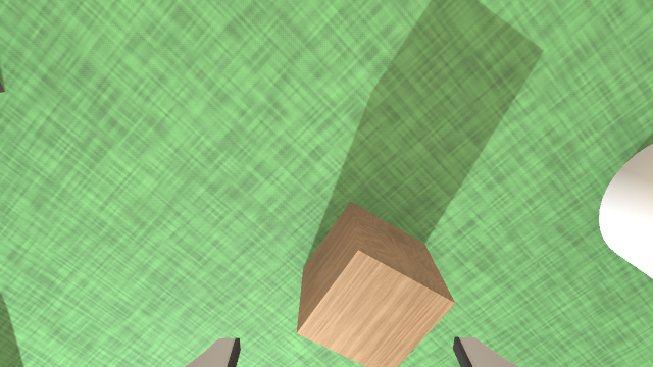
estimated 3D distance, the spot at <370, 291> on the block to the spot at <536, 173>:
4.5 inches
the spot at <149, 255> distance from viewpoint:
8.3 inches
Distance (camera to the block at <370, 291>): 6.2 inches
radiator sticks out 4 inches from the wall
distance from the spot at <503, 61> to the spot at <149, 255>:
8.7 inches
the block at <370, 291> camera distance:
6.2 inches
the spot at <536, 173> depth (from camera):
7.6 inches
